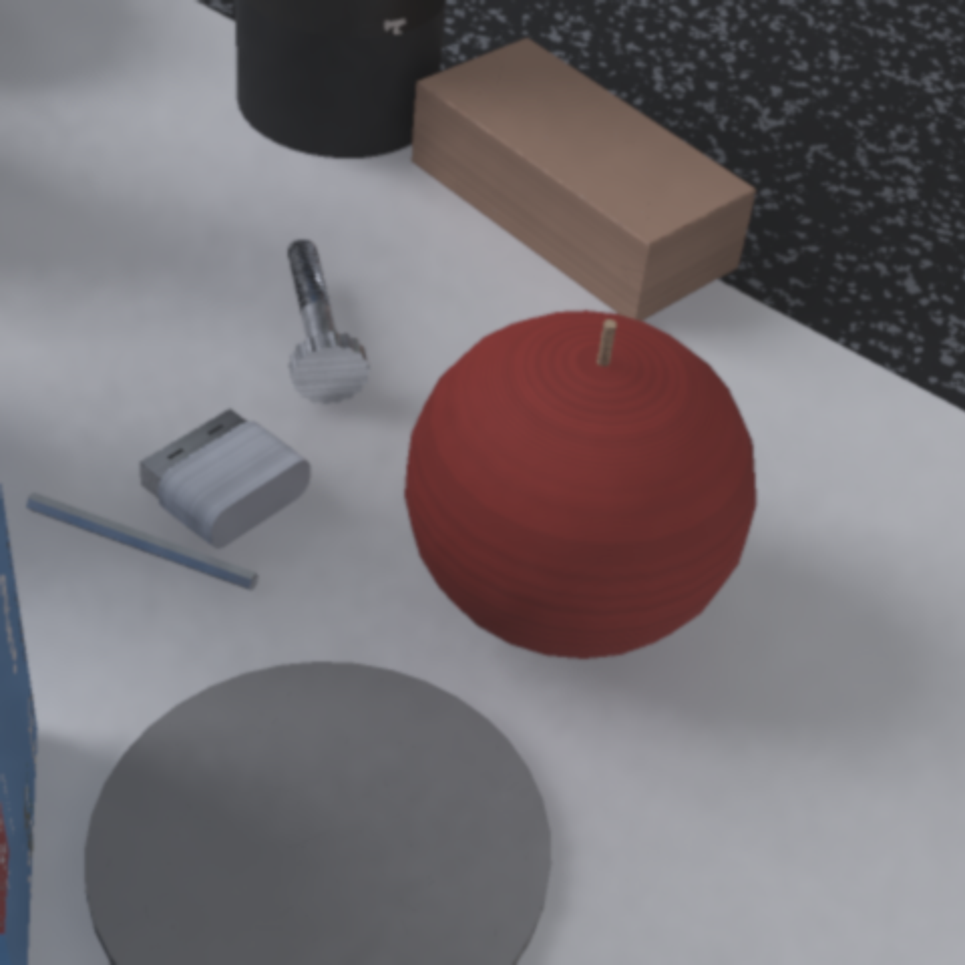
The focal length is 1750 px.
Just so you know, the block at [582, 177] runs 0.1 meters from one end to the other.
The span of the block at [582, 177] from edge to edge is 0.051 meters.
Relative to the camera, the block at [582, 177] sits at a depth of 0.472 meters.
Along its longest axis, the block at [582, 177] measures 0.1 meters.
